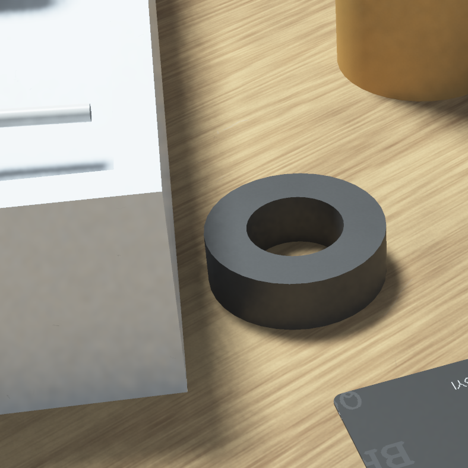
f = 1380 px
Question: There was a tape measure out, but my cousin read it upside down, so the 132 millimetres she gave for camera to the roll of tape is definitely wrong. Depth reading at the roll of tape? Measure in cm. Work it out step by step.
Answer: True size ≈ 5.8 cm
Opposite edges: (205, 251), (386, 251)
Size in the image = 386 - 205 = 181 px
Distance = focal length * true size / size in the image = 1380 * 5.8 / 181 = 44.2 cm
